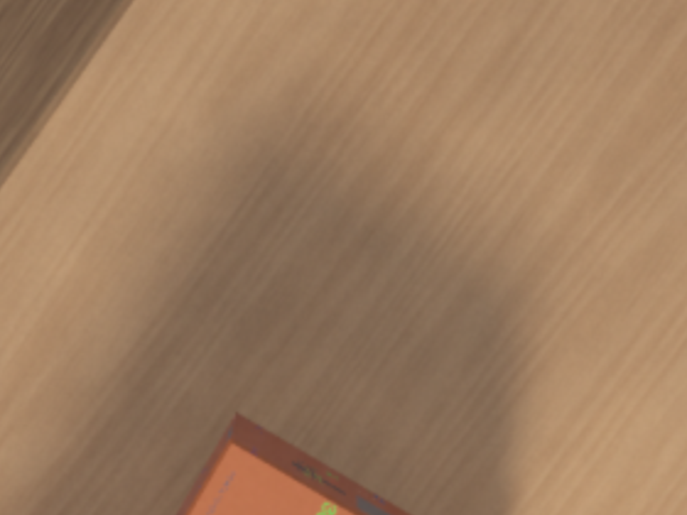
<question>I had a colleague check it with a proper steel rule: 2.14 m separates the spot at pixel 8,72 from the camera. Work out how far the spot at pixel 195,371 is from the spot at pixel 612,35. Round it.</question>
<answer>0.14 m</answer>
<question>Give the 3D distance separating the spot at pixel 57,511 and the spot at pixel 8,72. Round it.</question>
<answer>1.06 m</answer>
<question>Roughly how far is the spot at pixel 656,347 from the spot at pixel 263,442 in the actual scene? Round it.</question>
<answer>0.11 m</answer>
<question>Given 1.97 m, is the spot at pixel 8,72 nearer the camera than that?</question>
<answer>no</answer>
